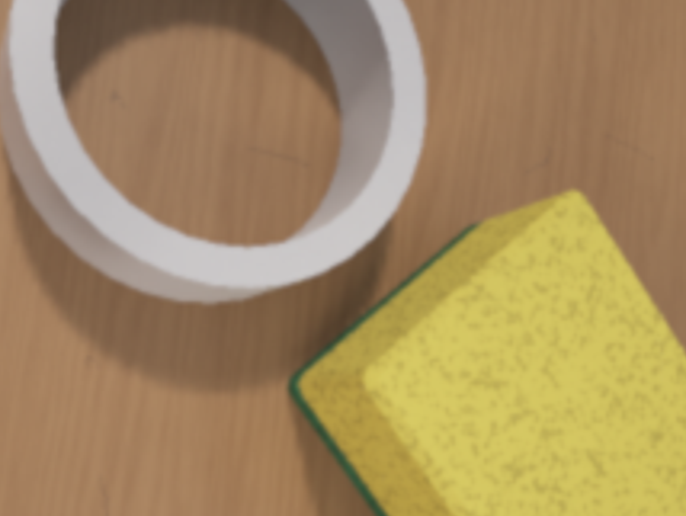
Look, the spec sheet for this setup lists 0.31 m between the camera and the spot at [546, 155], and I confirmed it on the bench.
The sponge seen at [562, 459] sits 0.23 m from the camera.
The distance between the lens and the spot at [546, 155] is 0.31 m.
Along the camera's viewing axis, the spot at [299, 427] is 0.25 m out.
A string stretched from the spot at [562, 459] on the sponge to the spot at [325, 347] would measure 0.07 m.
